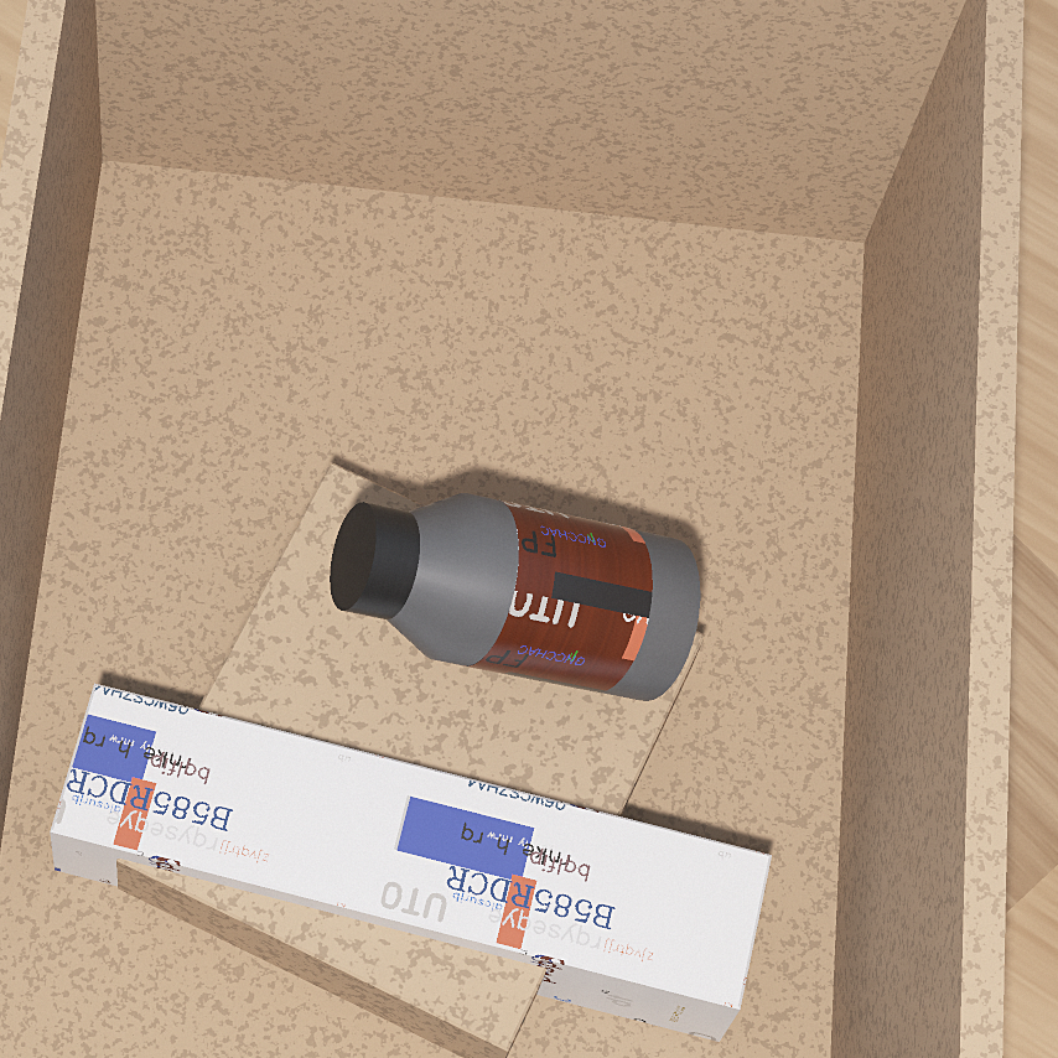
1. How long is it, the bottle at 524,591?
Looks like 4 inches.
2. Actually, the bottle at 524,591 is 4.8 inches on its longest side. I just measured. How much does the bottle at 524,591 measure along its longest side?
From what you told me, 4.8 inches.
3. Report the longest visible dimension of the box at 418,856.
9.2 inches end to end.
